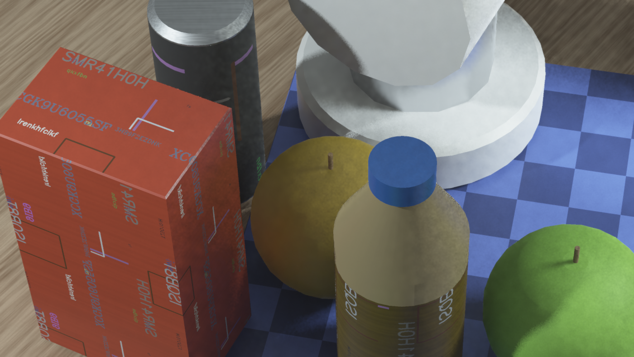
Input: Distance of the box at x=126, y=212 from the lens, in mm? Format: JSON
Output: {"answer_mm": 773}
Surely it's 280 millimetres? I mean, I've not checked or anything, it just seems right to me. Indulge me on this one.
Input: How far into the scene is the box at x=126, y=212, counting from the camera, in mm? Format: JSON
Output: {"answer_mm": 773}
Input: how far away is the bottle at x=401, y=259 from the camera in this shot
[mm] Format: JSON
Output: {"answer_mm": 773}
